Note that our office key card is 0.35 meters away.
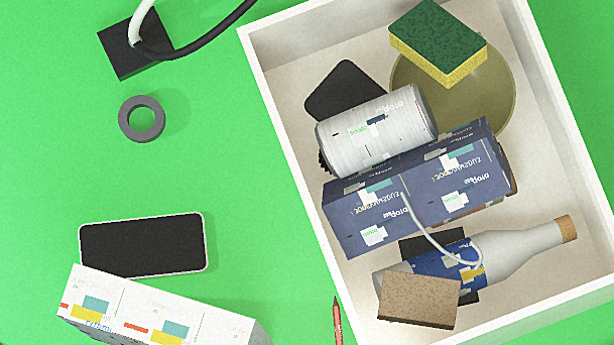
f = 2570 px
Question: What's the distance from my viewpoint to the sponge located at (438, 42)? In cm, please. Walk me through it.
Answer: Real size: about 10.0 cm
Edge pixels: (403, 16), (472, 69)
Size in pixels = sqrt((472 - 403)^2 + (69 - 16)^2) = 87 px
Depth = focal length * real size / size in pixels = 2570 * 10.0 / 87 = 295.4 cm
